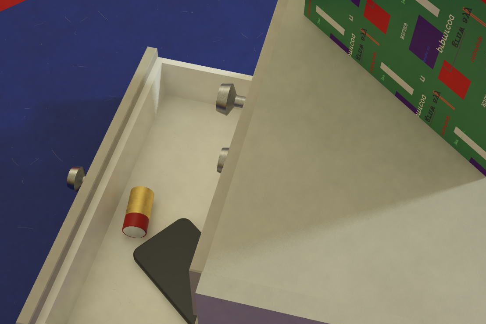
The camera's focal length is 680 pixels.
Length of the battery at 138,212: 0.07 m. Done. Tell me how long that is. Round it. 0.07 m
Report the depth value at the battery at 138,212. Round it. about 0.91 m
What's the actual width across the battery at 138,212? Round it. about 0.03 m
